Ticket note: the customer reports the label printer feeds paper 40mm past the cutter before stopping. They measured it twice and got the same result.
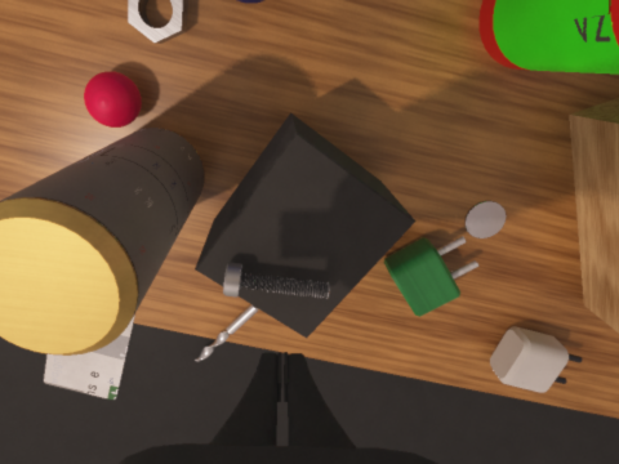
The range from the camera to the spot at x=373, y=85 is 226mm.
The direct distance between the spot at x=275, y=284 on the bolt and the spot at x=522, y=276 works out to 181mm.
